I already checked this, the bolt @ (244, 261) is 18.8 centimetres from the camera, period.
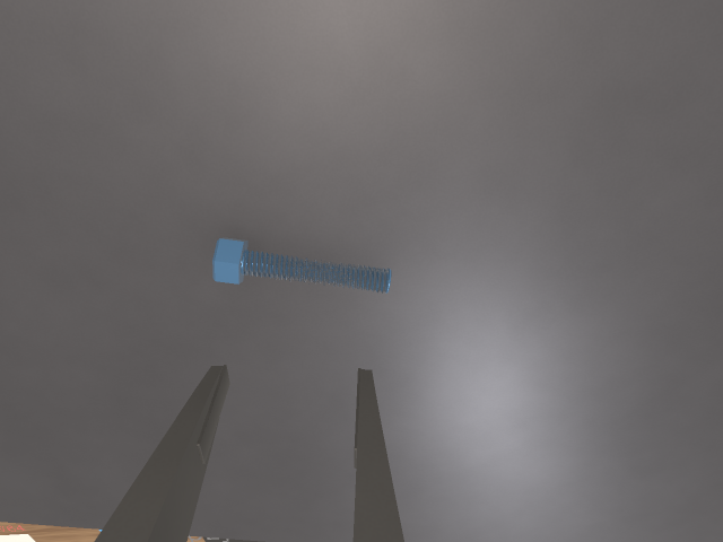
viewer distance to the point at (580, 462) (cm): 27.2
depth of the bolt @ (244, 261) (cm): 18.8
